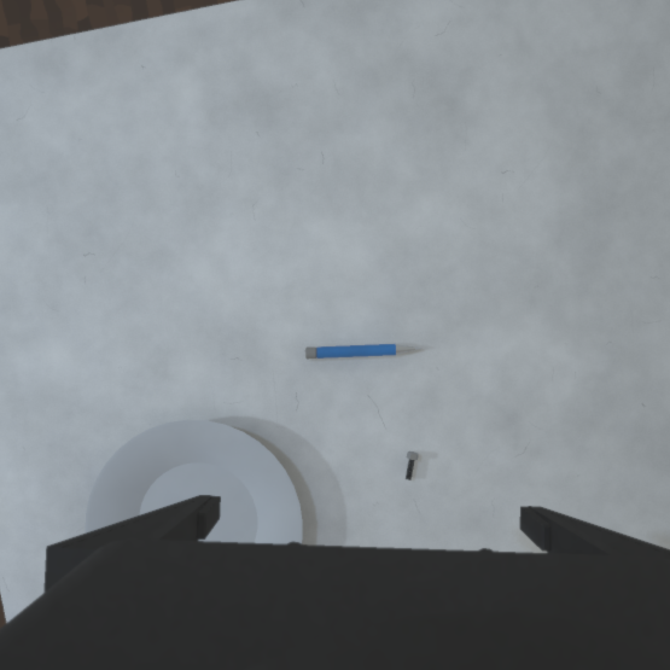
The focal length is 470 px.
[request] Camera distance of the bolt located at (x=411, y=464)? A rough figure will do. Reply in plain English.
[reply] Approximately 37cm.
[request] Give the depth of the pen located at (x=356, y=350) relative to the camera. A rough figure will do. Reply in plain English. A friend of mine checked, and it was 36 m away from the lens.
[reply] Roughly 36cm. The 36 m figure must have the wrong number or unit.
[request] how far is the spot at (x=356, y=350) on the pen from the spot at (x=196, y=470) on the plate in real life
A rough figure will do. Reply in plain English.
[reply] It comes to 16cm.
